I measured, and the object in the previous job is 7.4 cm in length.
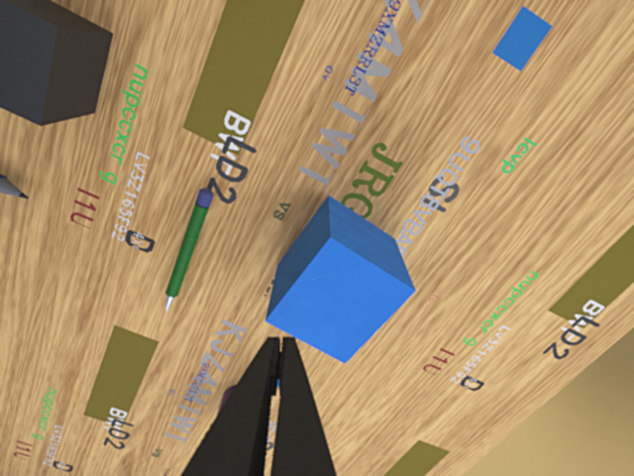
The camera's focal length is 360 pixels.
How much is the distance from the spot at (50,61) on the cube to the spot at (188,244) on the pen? around 10.3 cm
